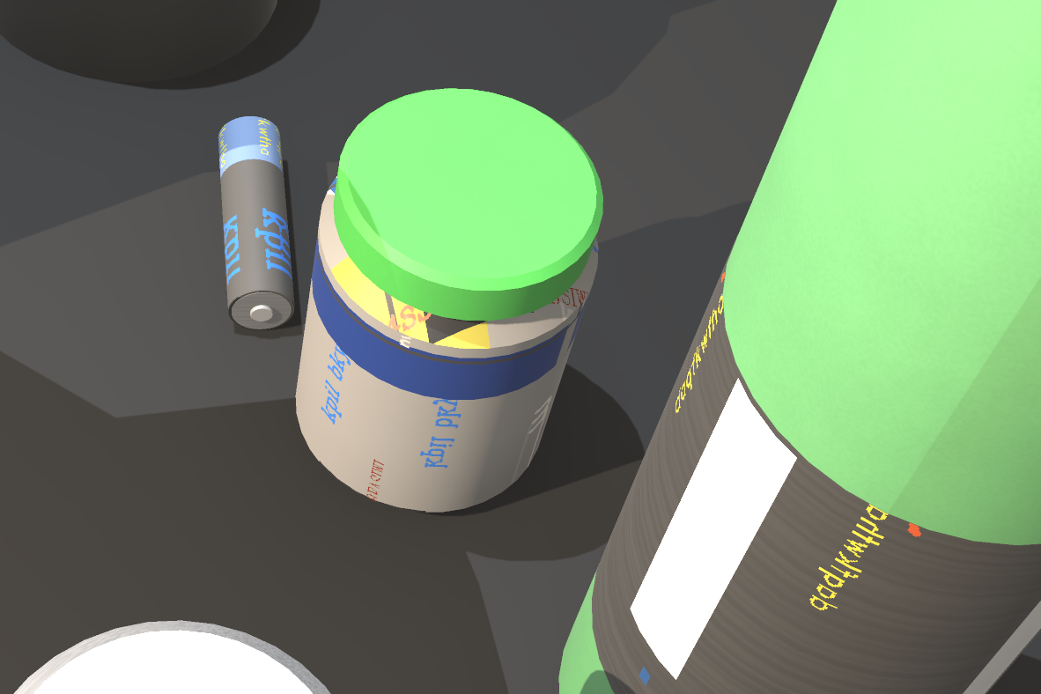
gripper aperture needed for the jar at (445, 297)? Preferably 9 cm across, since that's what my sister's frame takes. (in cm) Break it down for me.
Distance ≈ 43.1 cm
Edges: (314, 257), (572, 343)
Size in pixels = √((572 - 314)² + (343 - 257)²) = 272 px
Focal length ≈ 1820 px
Real size = distance × size in pixels / focal length = 43.1 × 272 / 1820 = 6.4 cm
